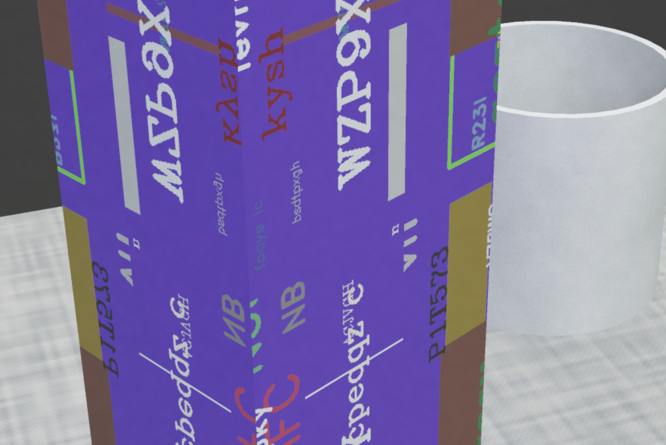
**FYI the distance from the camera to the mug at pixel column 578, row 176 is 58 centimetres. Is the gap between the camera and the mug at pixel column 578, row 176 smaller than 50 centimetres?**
No

